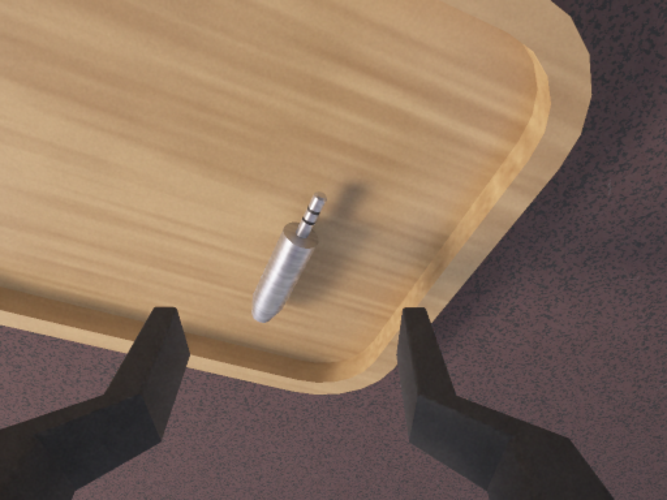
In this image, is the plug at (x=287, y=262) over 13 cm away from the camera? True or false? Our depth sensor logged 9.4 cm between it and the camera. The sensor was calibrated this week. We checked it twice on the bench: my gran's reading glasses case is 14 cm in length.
False

